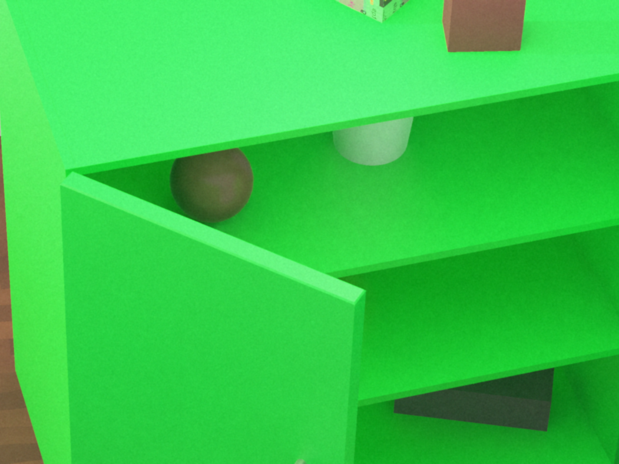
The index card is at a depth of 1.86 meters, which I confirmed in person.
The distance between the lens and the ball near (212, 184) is 1.71 meters.
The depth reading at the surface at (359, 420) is 1.98 meters.
